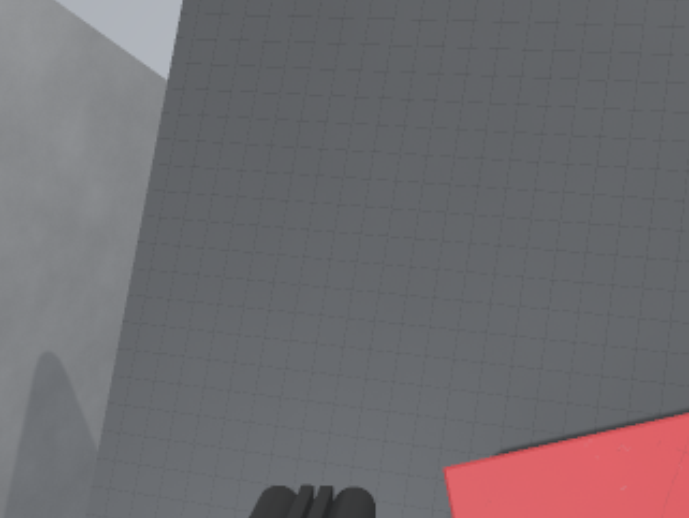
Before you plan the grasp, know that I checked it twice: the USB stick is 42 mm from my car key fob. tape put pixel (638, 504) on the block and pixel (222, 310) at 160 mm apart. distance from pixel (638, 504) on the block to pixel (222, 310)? 160 mm
